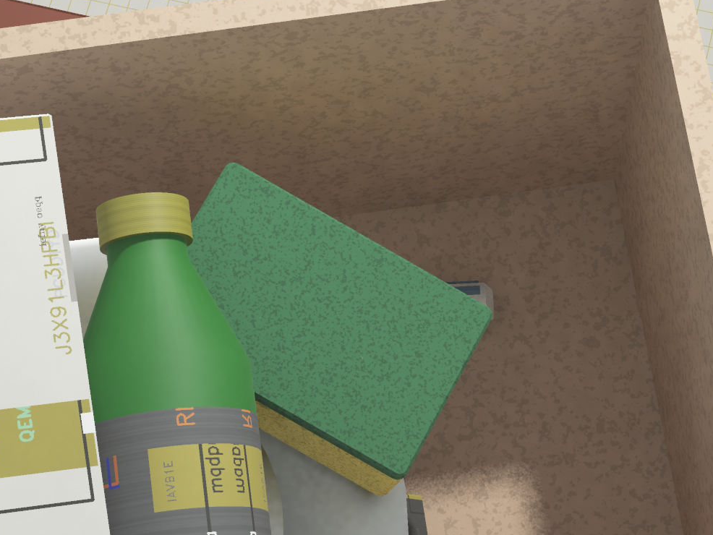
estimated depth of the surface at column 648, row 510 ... 925 mm
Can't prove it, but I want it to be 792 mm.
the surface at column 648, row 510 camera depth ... 925 mm
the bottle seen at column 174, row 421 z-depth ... 746 mm
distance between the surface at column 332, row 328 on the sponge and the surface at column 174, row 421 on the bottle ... 86 mm
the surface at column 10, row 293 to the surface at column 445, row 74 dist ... 220 mm
